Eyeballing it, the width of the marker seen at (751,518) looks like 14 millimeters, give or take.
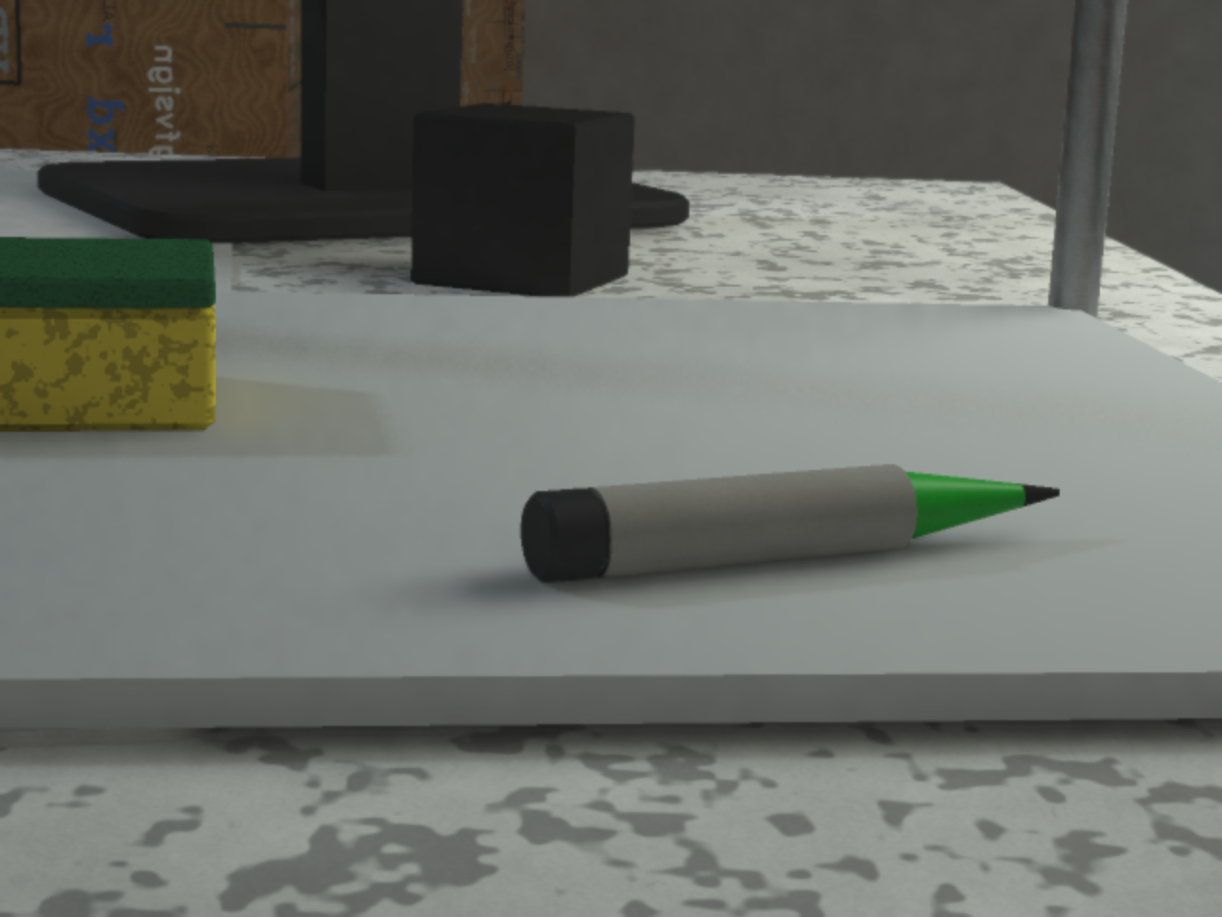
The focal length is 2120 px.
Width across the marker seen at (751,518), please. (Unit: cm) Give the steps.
Depth ≈ 34.5 cm
Edges: (786, 473), (794, 559)
Size in the image = sqrt((794 - 786)^2 + (559 - 473)^2) = 86 px
Real size = depth * size in the image / focal length = 34.5 * 86 / 2120 = 1.4 cm
